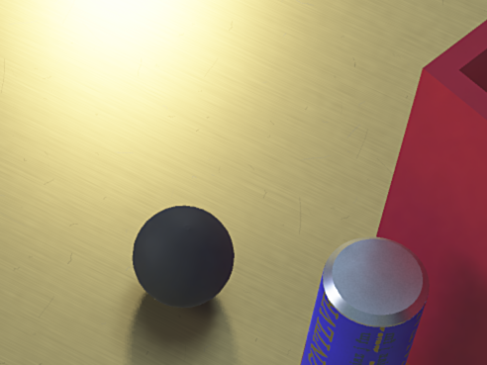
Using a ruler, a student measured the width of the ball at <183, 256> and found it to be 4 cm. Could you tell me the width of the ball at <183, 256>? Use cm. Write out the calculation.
Real span = 4.0 cm (your figure)
There's nothing to calculate: the width is 4.0 cm.
